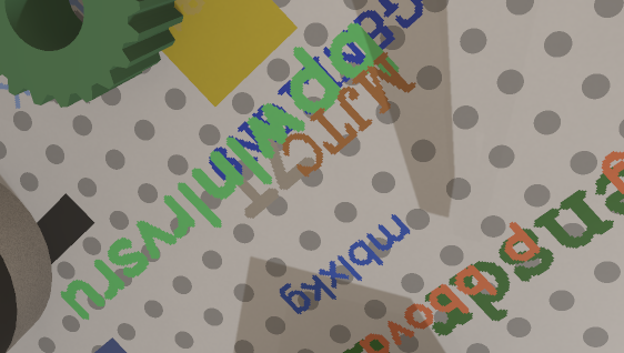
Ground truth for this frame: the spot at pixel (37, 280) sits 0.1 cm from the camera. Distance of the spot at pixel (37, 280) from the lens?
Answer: 0.1 cm can't be right. It looks like about 15.4 cm.
